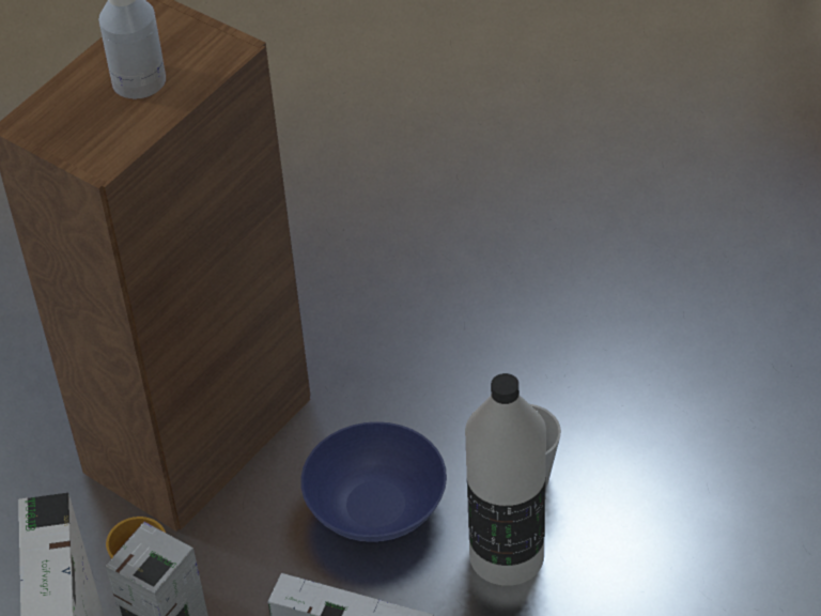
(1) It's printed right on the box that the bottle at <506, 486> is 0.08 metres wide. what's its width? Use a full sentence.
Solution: The width across the bottle at <506, 486> works out to 0.08 metres.
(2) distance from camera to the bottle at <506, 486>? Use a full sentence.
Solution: The bottle at <506, 486> sits 2.09 metres from the camera.
